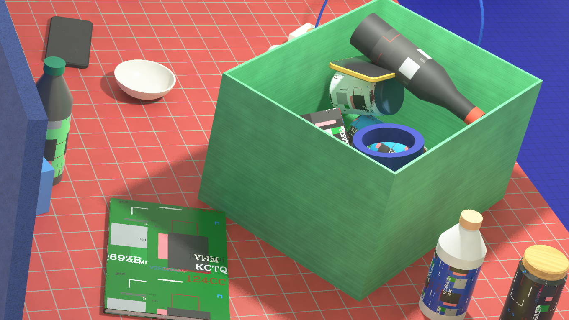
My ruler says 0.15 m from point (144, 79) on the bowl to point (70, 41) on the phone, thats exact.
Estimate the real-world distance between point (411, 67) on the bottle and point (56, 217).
The straight-line distance between point (411, 67) on the bottle and point (56, 217) is 0.57 m.
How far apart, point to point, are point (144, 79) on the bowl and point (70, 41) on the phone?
Measured in 3D, the distance from point (144, 79) on the bowl to point (70, 41) on the phone is 0.15 m.
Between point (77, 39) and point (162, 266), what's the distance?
A straight line from point (77, 39) to point (162, 266) would be 0.59 m long.
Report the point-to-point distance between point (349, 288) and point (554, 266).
From point (349, 288) to point (554, 266) it is 0.29 m.
